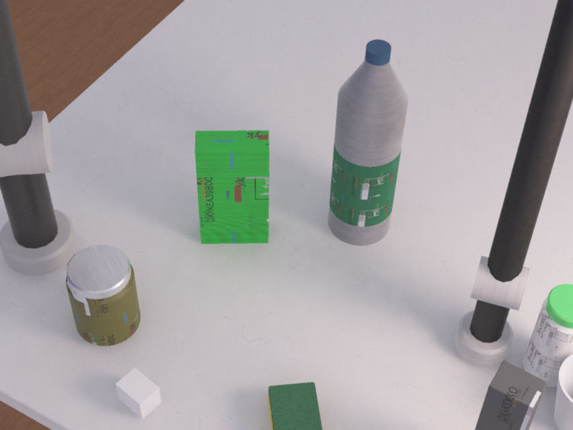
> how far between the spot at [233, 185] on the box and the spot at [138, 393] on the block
about 11.6 inches
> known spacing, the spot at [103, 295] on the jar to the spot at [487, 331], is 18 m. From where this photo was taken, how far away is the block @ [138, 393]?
about 45.2 inches
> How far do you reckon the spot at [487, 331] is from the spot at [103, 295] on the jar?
It looks closer to 18.4 inches, so I'd double-check that 18 m.
